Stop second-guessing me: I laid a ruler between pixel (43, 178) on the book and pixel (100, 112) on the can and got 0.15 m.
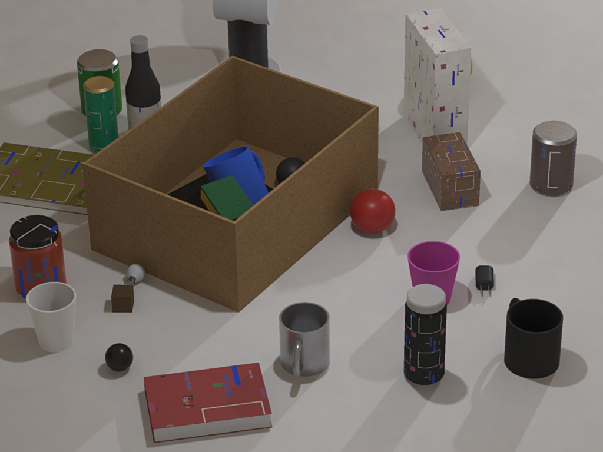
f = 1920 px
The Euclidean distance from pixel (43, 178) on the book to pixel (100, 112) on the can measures 0.15 m.
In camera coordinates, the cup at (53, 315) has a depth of 2.87 m.
